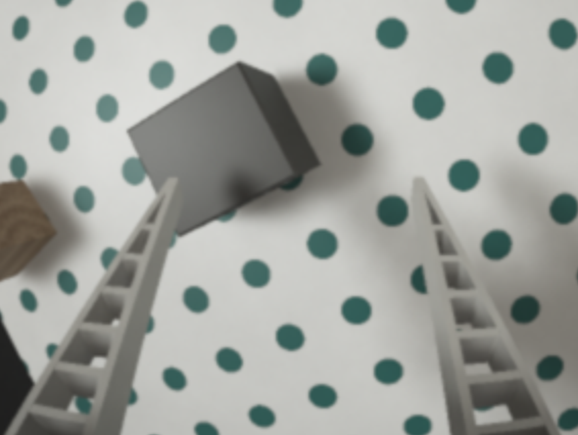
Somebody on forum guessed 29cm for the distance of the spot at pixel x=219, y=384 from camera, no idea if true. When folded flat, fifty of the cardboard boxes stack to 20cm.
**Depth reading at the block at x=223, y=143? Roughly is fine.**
18cm

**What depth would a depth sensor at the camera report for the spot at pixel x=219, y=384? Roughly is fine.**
26cm

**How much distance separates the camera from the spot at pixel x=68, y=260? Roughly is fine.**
27cm

